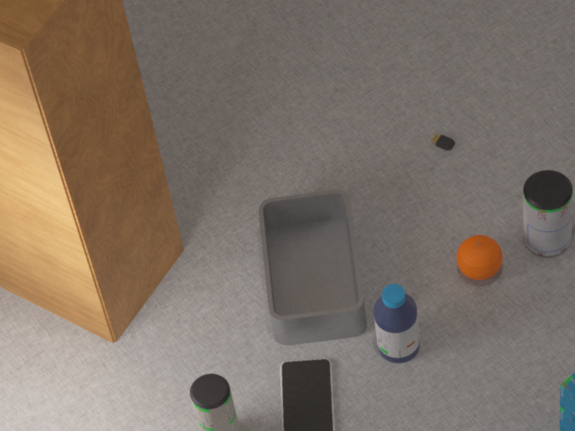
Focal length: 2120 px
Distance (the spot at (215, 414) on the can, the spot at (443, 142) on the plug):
0.6 m
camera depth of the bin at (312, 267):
3 m
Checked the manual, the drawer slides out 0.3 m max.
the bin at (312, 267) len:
0.2 m
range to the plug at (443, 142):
3.1 m
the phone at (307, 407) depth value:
2.9 m
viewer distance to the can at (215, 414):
2.7 m
